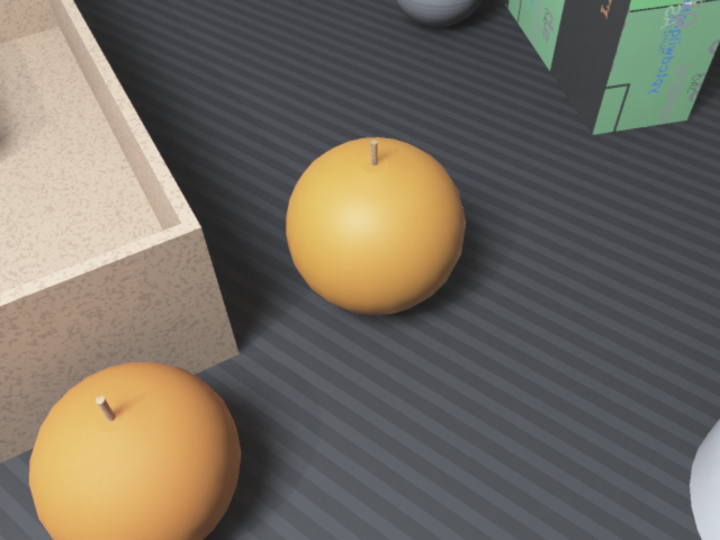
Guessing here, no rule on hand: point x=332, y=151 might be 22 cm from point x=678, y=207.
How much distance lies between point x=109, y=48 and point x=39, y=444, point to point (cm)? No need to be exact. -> 31 cm
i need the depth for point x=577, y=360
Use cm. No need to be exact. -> 27 cm
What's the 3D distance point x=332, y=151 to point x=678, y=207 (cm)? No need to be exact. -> 18 cm
